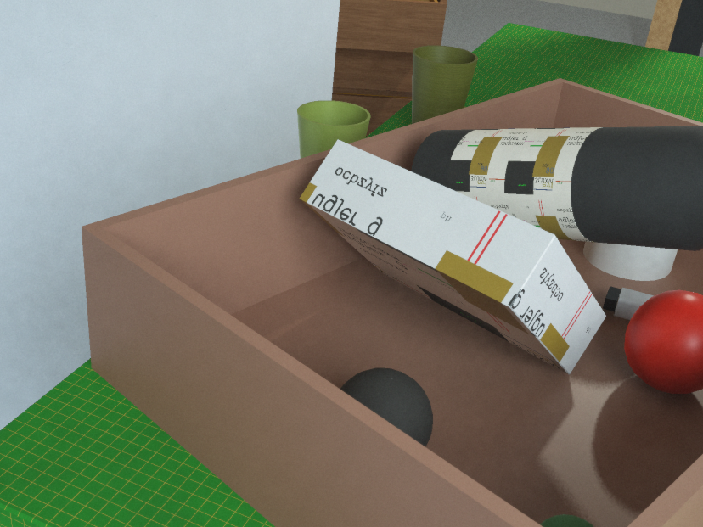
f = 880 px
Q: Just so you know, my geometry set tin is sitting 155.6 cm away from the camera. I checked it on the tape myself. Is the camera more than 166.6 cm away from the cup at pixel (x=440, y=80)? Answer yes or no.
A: No
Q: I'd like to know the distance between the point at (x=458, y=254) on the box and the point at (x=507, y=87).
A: 79.8 cm
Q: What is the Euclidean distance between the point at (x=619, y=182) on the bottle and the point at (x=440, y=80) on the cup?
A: 47 cm
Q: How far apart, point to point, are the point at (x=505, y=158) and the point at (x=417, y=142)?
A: 13.7 cm
